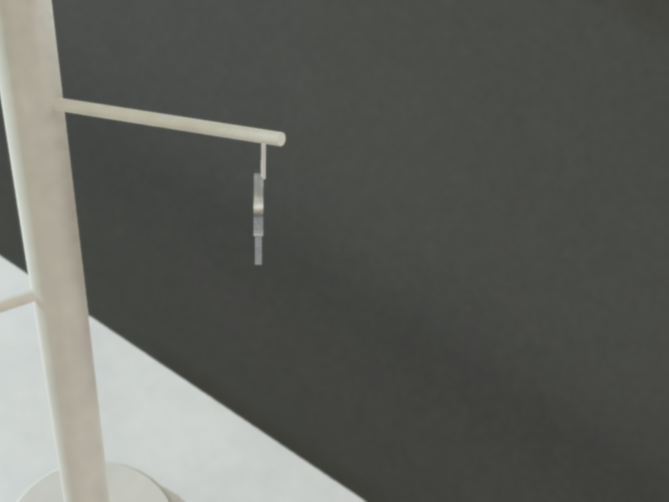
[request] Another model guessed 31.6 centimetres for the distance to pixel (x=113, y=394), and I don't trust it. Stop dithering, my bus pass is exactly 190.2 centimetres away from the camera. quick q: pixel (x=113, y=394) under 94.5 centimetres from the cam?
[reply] no
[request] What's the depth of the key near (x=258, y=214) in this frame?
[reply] 76.4 centimetres
